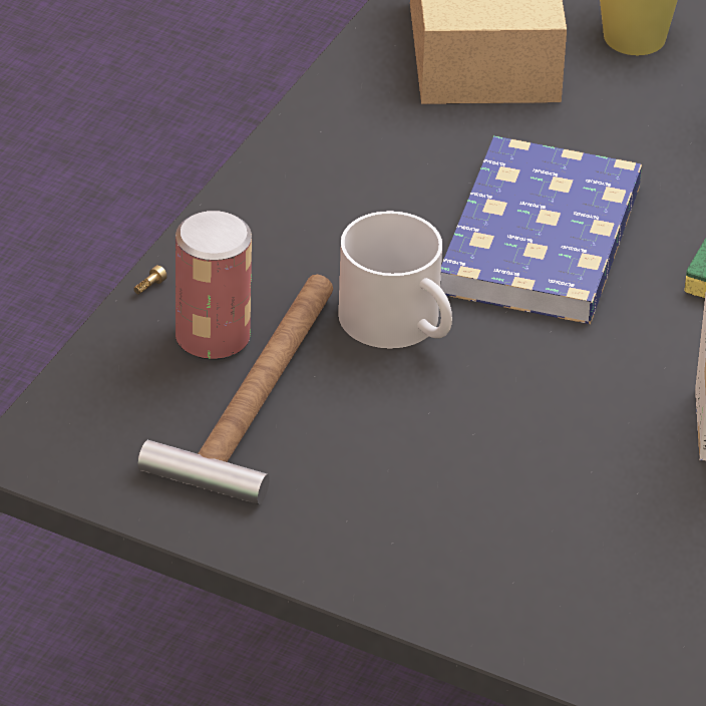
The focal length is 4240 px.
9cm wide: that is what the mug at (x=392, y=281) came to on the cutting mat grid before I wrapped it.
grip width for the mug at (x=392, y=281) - 9cm
